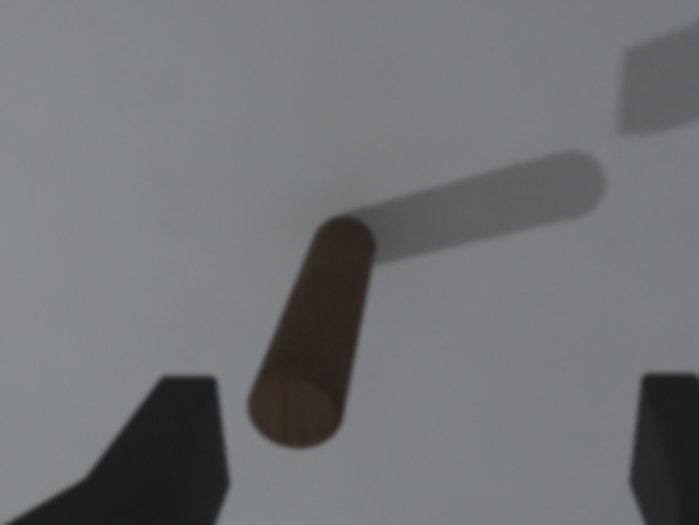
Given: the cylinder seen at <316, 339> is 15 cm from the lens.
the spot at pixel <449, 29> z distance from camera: 18.2 cm
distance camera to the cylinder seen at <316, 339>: 15 cm
